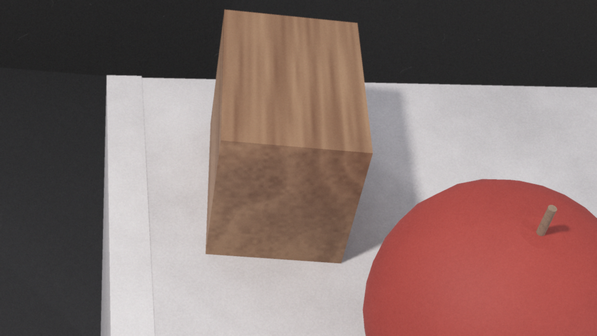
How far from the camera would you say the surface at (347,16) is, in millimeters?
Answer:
716 mm
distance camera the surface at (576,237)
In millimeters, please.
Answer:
285 mm
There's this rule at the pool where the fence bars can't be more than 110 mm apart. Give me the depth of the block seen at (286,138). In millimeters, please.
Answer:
324 mm
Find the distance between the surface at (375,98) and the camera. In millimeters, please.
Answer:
430 mm
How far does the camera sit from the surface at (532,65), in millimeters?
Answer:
757 mm
